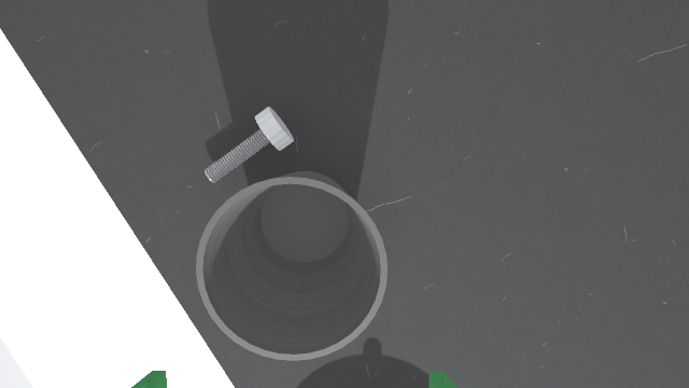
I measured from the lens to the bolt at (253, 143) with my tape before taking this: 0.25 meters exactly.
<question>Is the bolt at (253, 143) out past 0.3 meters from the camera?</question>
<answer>no</answer>
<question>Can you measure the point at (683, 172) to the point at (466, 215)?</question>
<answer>0.1 meters</answer>
